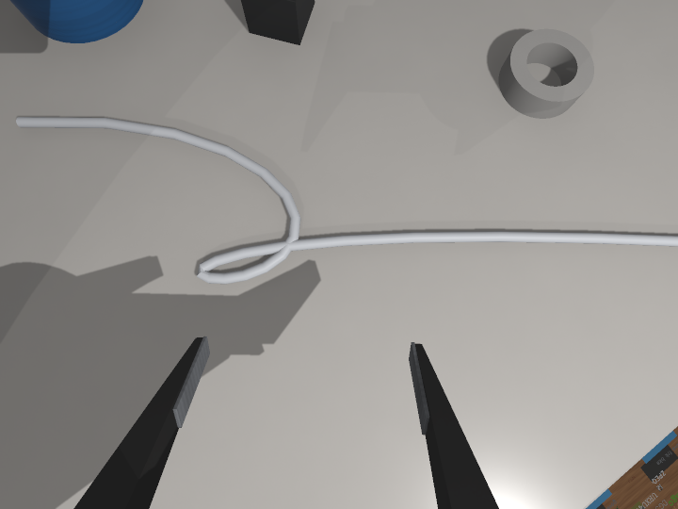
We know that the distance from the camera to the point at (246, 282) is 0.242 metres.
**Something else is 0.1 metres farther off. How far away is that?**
It works out to 0.342 metres.

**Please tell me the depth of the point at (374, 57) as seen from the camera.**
The camera is separated from the point at (374, 57) by 0.279 metres.

